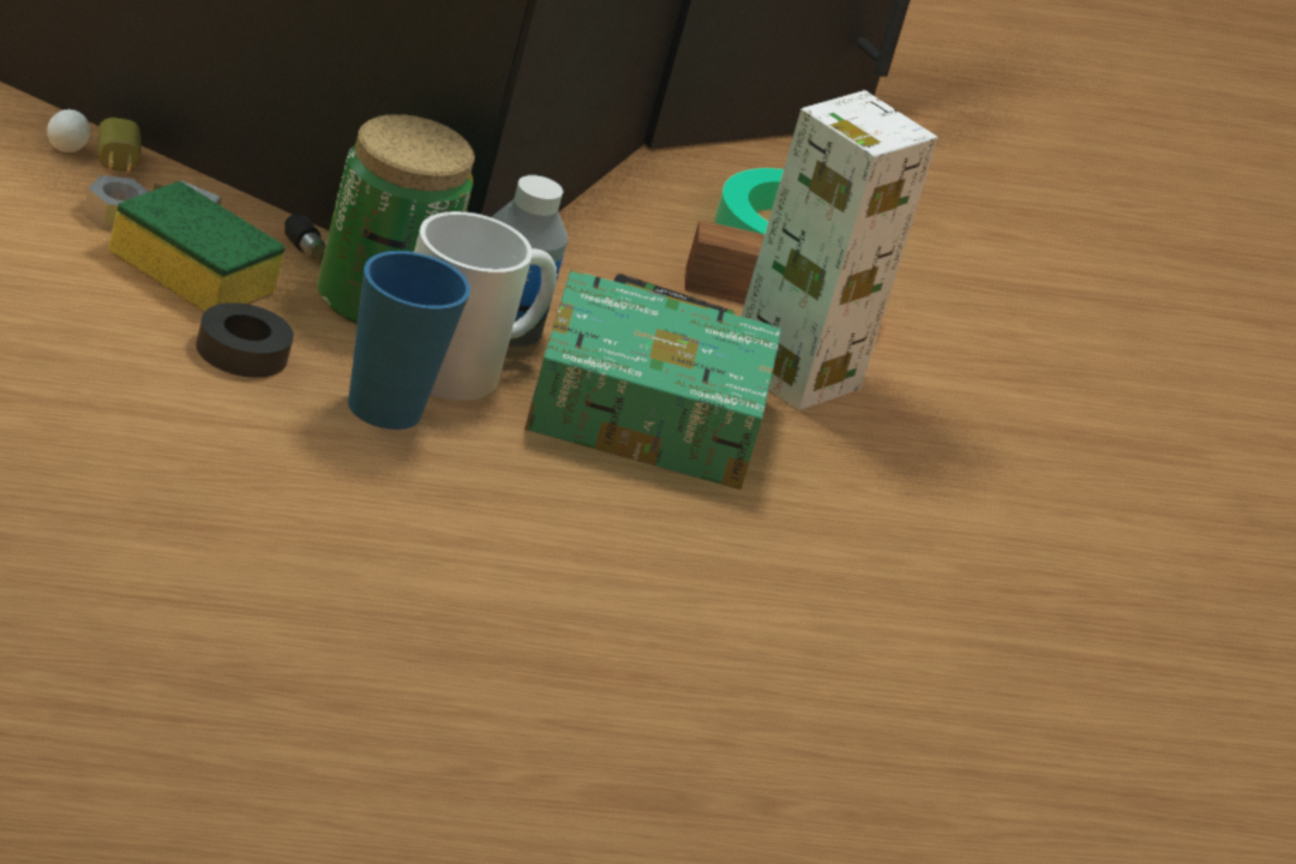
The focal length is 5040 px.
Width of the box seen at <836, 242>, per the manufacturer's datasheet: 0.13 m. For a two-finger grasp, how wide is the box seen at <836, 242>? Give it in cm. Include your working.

Physical size = 13.0 cm (from the question)
No estimate is needed, so the answer is 13.0 cm.
